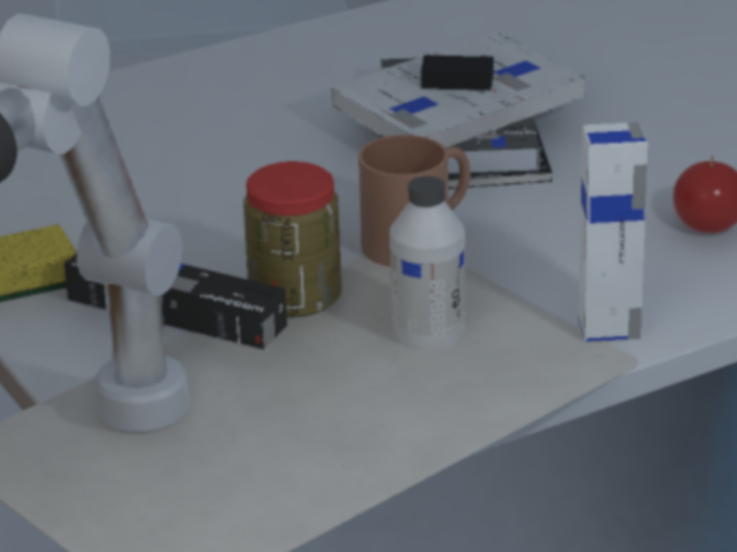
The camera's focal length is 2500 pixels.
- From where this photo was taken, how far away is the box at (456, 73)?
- The box at (456, 73) sits about 238 cm away.
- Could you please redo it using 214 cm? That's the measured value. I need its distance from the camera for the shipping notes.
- That's given as 214 cm.
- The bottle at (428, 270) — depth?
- 184 cm from the camera.
